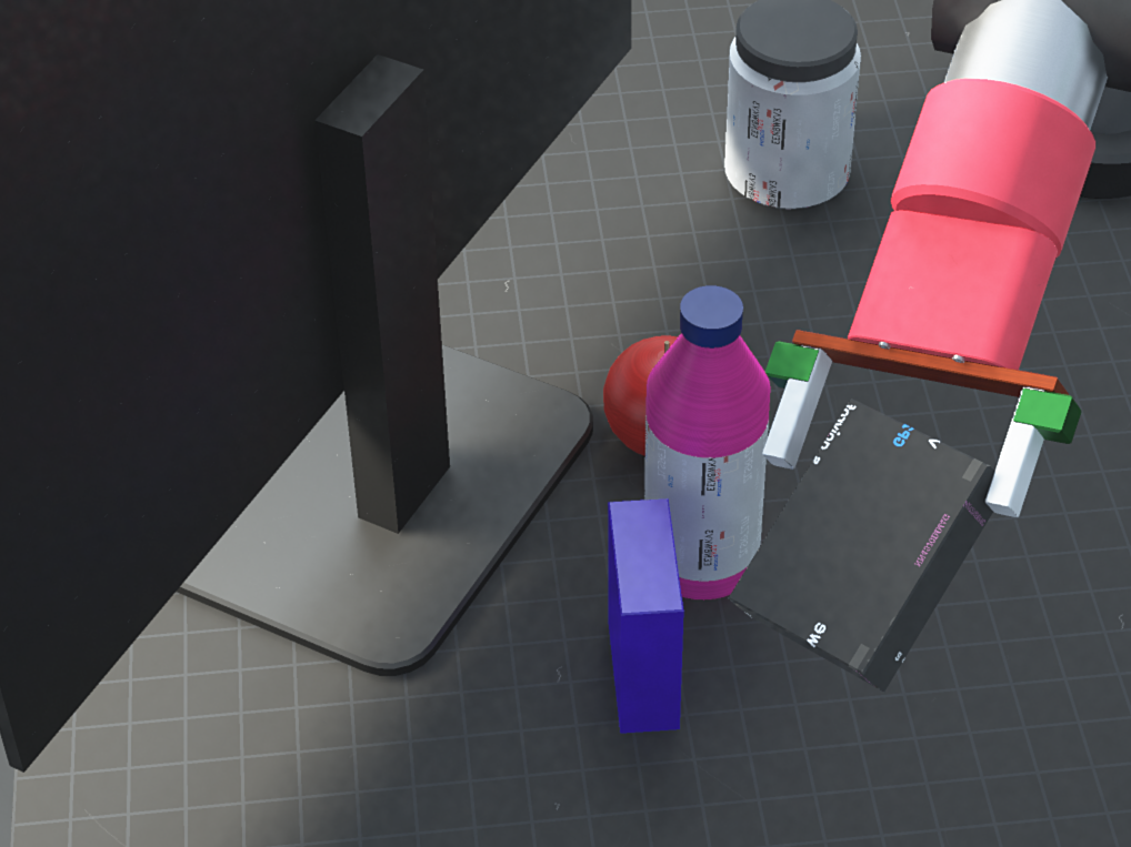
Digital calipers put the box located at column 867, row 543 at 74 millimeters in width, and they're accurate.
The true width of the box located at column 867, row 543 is 74 millimeters.
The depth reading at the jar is 1443 millimeters.
